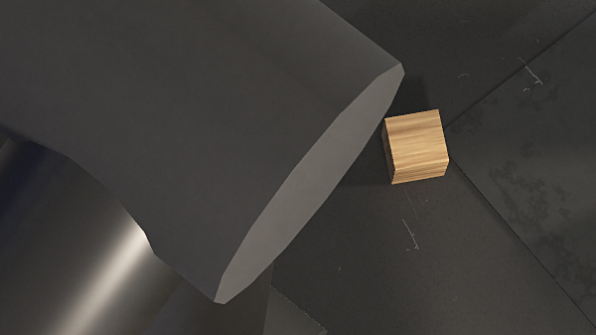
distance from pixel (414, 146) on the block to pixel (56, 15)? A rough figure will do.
0.57 m
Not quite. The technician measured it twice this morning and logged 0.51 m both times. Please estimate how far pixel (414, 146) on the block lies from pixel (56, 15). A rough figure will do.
0.51 m
